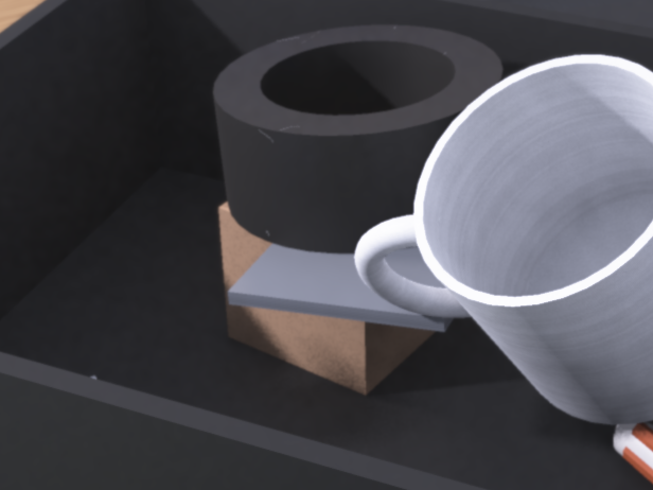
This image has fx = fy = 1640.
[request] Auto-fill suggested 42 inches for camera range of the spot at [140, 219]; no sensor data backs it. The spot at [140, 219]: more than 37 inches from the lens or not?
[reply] no
